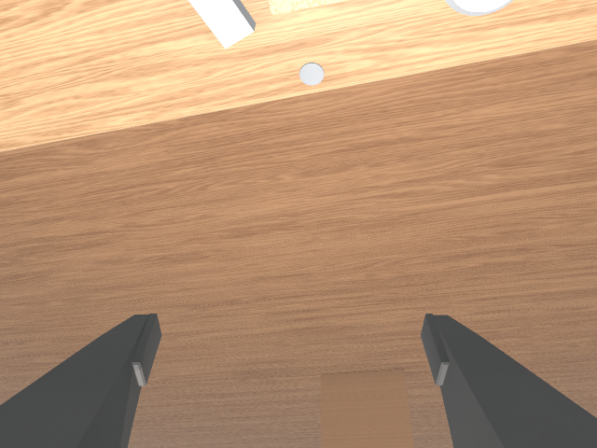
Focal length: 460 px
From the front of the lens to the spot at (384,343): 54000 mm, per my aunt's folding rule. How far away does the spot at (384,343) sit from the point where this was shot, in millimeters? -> Roughly 2453 mm. The 54000 mm figure must have the wrong number or unit.
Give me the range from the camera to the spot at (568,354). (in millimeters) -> about 2487 mm
